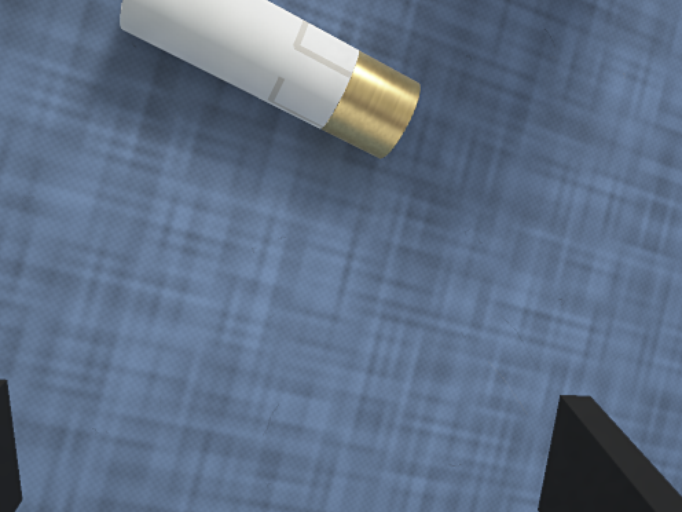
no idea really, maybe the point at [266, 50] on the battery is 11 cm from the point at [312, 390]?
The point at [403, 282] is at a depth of 17 cm.
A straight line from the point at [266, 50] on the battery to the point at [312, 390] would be 9 cm long.
